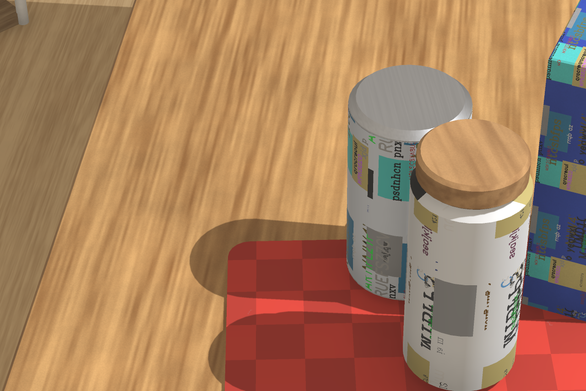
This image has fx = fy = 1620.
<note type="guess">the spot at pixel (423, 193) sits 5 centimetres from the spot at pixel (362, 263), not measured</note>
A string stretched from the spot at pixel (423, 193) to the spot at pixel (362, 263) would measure 13 centimetres.
